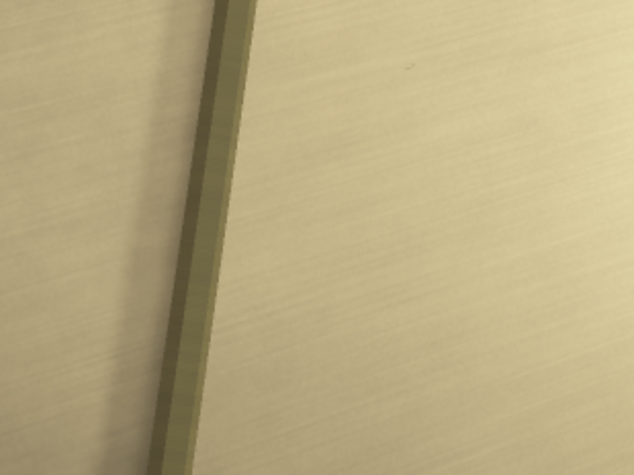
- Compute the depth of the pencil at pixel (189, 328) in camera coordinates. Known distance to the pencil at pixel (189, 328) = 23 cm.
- 23 cm
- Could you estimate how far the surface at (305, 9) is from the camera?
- 25.1 cm
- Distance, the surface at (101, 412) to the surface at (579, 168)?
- 12.1 cm
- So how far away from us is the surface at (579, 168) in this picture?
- 26.7 cm
